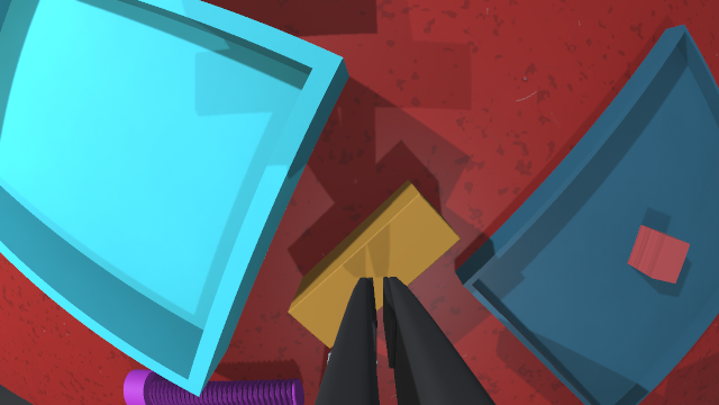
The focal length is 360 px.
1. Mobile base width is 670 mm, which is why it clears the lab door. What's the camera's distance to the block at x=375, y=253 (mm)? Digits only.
137
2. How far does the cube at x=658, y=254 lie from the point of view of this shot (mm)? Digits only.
148
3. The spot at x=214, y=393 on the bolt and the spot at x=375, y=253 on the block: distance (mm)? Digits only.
132
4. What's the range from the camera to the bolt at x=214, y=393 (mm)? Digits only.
175
